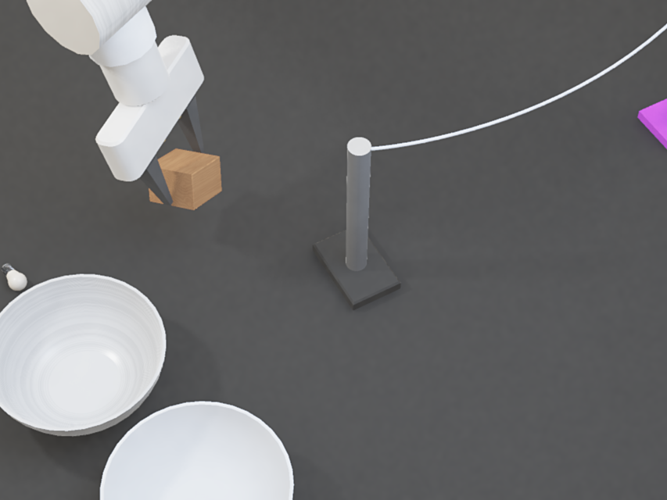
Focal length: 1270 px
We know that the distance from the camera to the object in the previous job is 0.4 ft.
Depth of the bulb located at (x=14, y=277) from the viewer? 4.5 ft
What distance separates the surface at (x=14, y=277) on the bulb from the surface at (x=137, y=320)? 0.5 ft
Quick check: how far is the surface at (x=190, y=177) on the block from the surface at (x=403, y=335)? 0.9 ft
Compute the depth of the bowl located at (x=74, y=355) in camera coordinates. 4.4 ft
